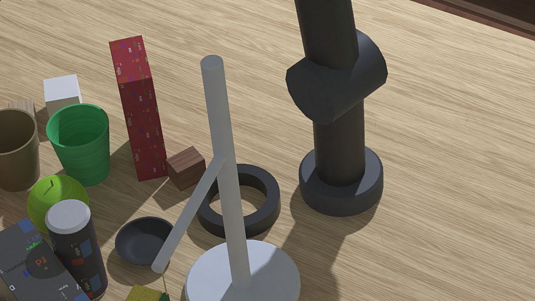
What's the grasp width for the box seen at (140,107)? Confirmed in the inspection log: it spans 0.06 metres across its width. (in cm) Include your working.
True size ≈ 6.0 cm (your figure)
Answer: 6.0 cm
